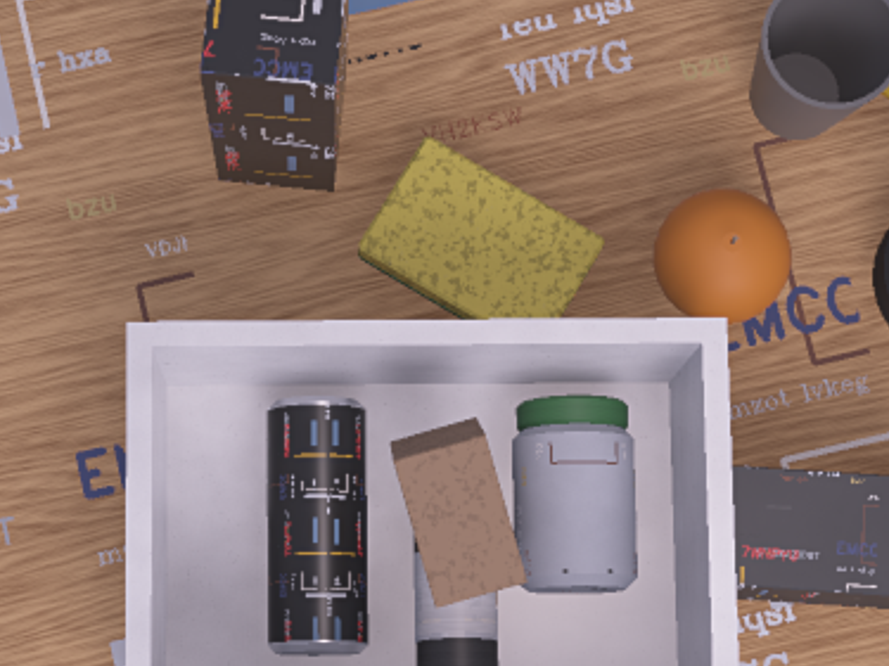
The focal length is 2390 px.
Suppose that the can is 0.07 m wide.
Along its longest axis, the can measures 0.19 m.
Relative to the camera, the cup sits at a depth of 1.82 m.
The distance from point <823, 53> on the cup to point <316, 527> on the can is 0.54 m.
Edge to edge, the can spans 0.07 m.
